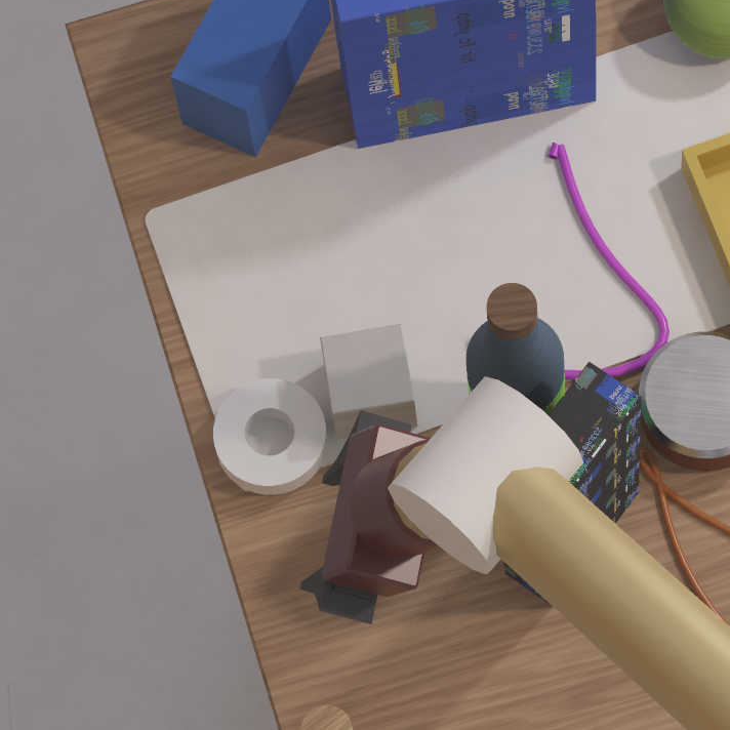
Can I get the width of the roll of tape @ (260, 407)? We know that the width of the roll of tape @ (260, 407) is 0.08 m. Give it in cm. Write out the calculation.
Real size ≈ 8.0 cm (given)
Answer: 8.0 cm
